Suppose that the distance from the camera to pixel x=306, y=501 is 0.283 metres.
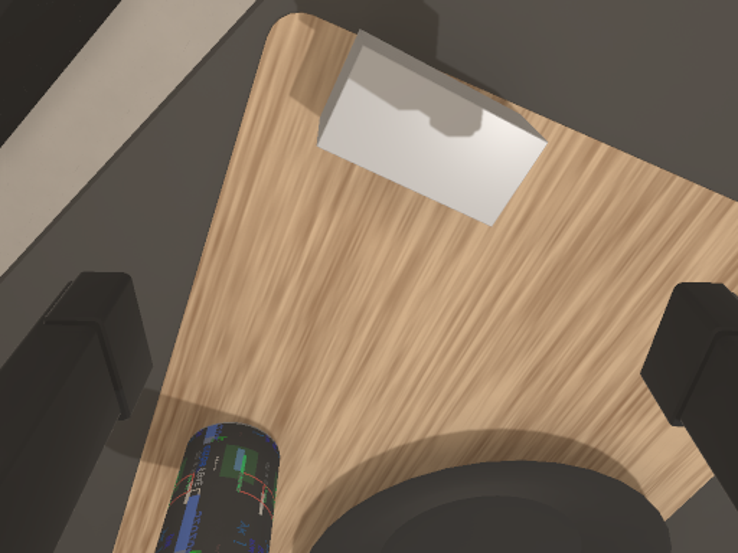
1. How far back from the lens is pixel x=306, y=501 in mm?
283 millimeters
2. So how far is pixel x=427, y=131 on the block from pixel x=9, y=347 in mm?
189 millimeters
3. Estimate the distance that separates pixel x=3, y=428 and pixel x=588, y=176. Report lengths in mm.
186 millimeters
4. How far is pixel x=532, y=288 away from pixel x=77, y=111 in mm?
846 millimeters
